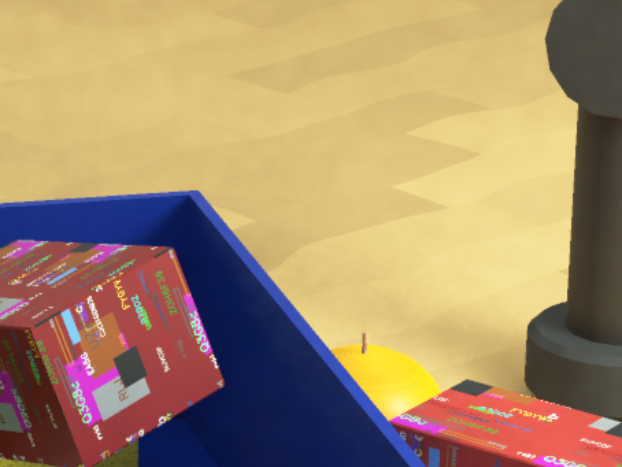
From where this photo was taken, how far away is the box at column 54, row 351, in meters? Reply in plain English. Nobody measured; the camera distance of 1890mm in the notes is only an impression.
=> The depth is 1.4 m.
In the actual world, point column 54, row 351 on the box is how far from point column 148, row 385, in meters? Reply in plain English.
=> I get 0.05 m.
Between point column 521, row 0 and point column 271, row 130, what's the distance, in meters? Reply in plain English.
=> My estimate is 0.37 m.
